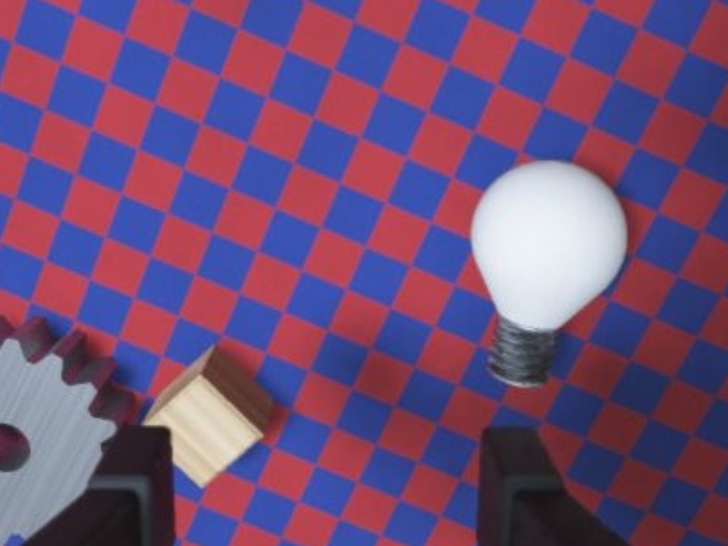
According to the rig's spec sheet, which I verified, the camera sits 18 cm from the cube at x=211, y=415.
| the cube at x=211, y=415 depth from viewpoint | 18 cm |
